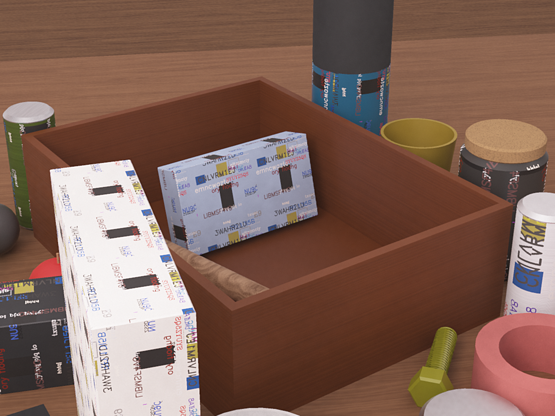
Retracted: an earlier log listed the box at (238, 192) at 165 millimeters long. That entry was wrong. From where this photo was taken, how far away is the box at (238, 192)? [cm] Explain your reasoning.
True size ≈ 16.7 cm
Edges: (166, 214), (311, 173)
Size in the image = √((311 − 166)² + (214 − 173)²) = 151 px
Focal length ≈ 1030 px
Distance from the camera = focal length × true size / size in the image = 1030 × 16.7 / 151 = 113.9 cm
